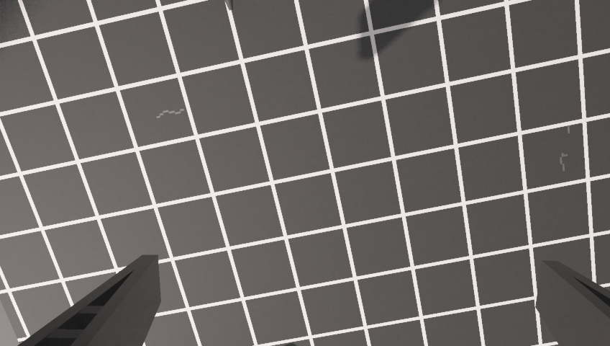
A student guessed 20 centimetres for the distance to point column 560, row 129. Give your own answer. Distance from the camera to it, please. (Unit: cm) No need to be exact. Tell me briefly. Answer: 18 centimetres, roughly.
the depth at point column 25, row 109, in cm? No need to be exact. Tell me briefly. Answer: It's 18 centimetres away.
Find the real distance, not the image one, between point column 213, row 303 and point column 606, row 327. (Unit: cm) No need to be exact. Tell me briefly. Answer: I'd say 13 centimetres.
